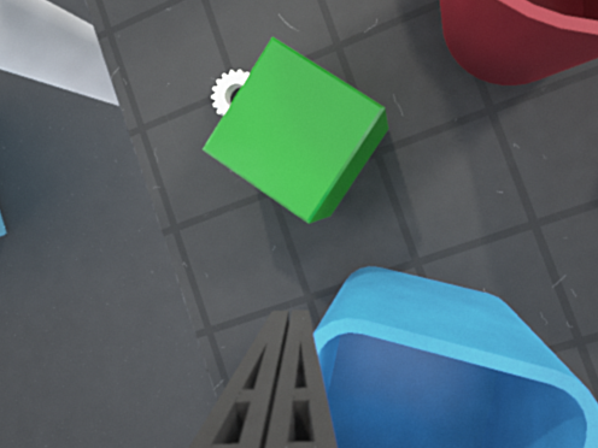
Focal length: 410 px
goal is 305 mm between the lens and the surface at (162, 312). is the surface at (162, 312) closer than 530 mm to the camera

no

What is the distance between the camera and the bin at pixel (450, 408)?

approx. 194 mm

